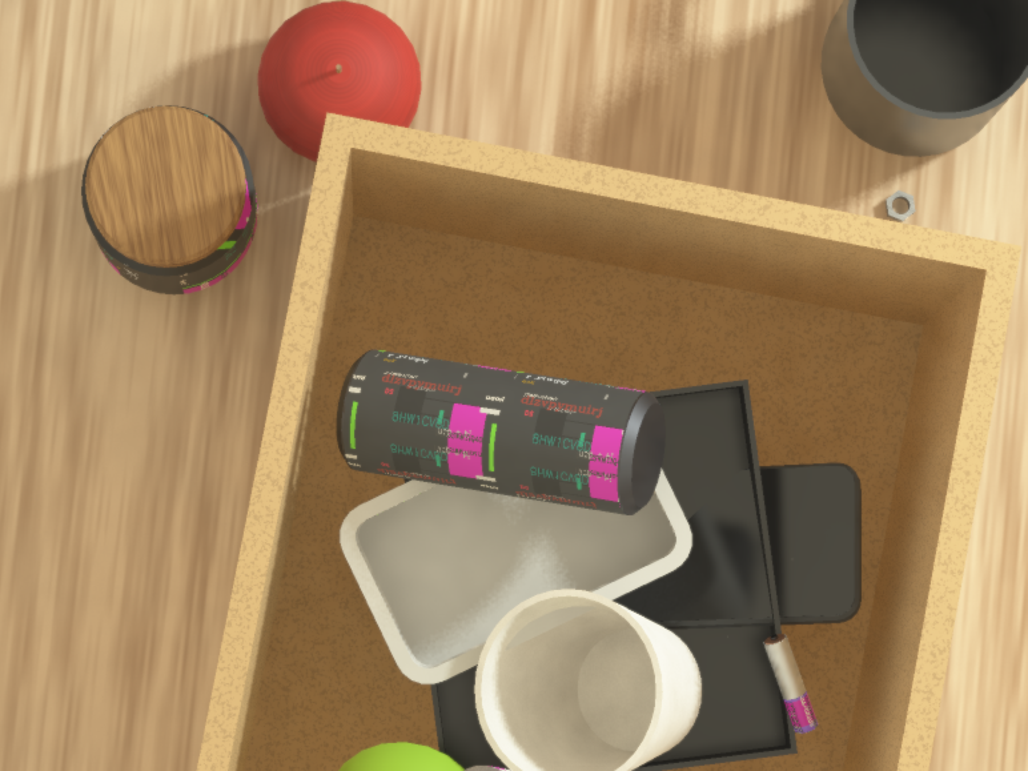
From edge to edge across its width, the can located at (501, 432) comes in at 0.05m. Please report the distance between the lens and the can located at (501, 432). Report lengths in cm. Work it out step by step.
True size = 5.0 cm (your figure)
Edges: (490, 491), (510, 370)
Apparent size = sqrt((510 - 490)^2 + (491 - 370)^2) = 123 px
Focal length: about 4380 px
Distance from the camera = focal length * true size / apparent size = 4380 * 5.0 / 123 = 178.0 cm
